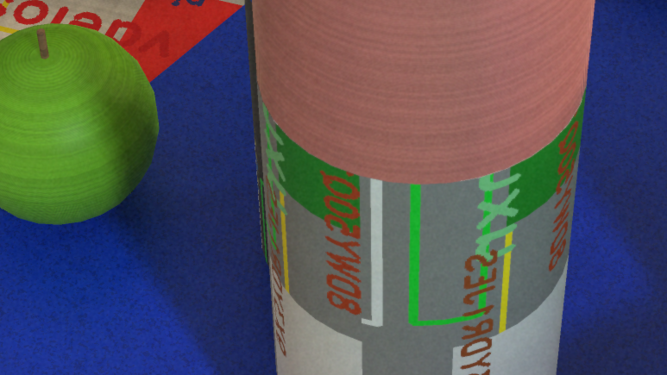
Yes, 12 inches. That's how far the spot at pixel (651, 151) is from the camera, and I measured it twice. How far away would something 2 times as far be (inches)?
24 inches

